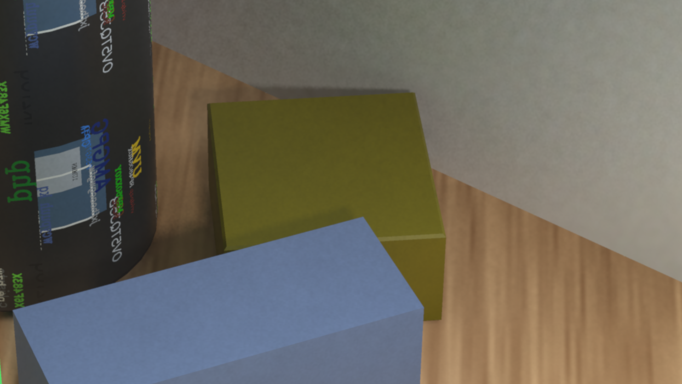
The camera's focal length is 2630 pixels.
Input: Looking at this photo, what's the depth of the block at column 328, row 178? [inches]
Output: 24.6 inches
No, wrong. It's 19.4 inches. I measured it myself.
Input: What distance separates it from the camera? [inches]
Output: 19.4 inches
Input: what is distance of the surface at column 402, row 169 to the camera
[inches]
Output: 19.5 inches
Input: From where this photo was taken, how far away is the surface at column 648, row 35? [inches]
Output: 18.8 inches
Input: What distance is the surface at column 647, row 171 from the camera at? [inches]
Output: 19.5 inches
